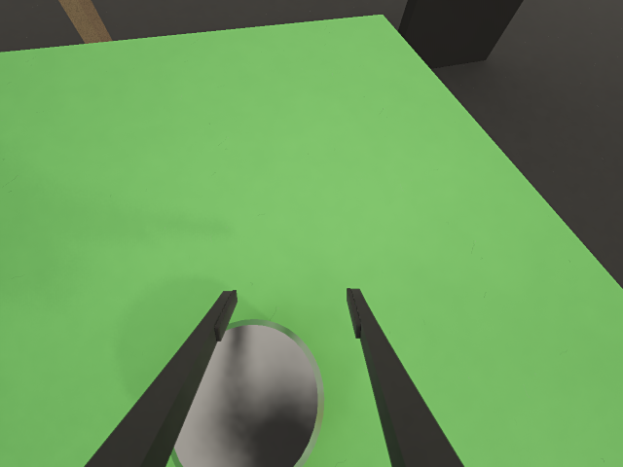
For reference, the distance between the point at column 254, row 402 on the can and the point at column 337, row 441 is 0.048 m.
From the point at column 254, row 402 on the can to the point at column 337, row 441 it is 0.048 m.
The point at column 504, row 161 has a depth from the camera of 0.215 m.
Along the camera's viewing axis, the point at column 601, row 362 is 0.148 m out.
